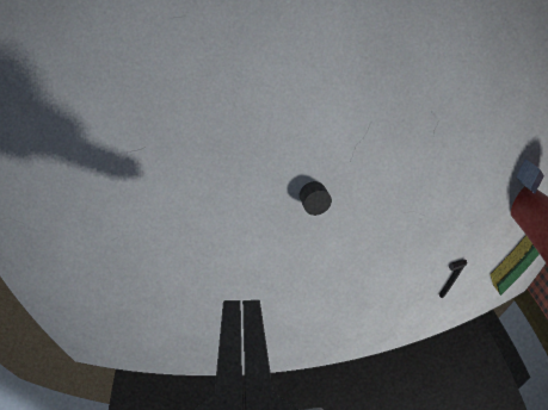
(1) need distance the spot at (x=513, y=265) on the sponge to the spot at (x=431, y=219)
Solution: Around 26.8 cm
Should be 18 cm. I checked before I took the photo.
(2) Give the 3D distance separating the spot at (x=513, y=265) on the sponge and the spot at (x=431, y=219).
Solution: 18 cm
